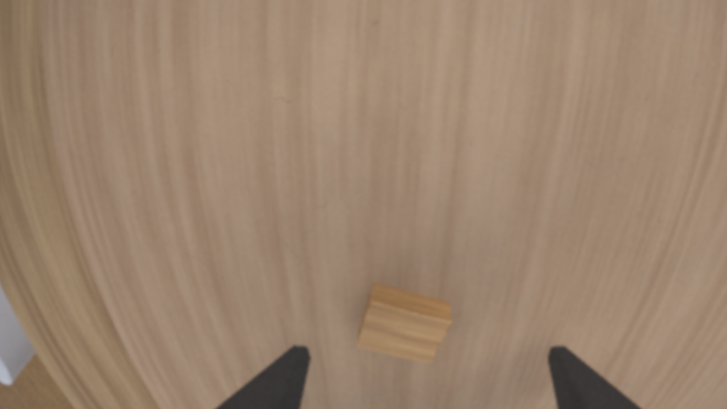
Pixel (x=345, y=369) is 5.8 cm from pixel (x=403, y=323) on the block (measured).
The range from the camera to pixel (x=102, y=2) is 12.2 cm.
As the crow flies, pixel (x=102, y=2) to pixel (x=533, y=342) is 25.7 cm.
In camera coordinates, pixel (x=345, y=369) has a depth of 18.4 cm.
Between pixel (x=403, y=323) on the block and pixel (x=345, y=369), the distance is 5.8 cm.
